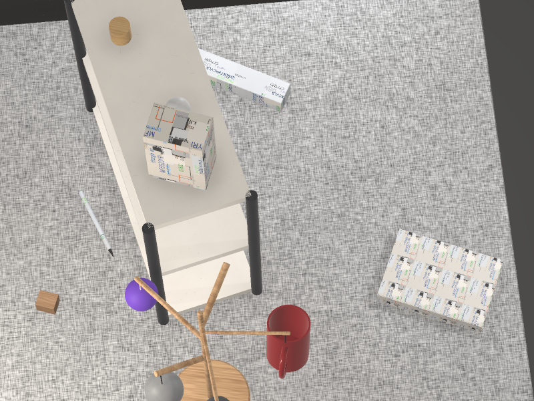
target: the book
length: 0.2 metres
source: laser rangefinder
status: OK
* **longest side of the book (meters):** 0.2
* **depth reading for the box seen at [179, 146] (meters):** 3.76
